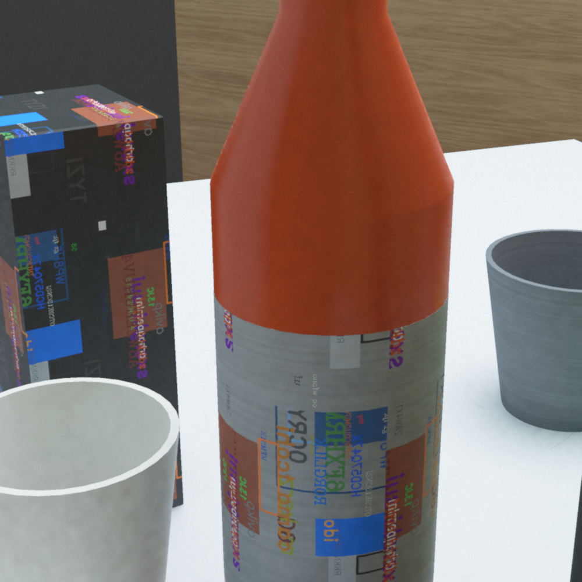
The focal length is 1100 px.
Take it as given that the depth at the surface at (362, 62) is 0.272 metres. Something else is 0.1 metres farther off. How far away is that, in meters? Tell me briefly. It works out to 0.372 metres.
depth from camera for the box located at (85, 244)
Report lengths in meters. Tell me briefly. Depth: 0.385 metres.
